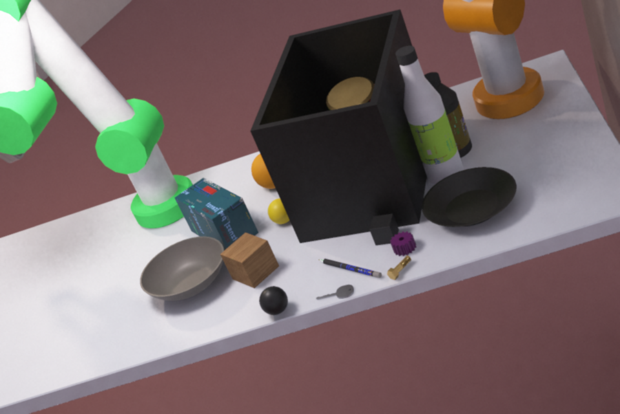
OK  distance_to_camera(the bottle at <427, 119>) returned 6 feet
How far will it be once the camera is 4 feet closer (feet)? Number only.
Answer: 2
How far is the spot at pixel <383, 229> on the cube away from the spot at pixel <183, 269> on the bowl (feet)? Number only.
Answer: 1.3
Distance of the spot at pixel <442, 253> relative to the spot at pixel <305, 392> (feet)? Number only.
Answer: 3.7
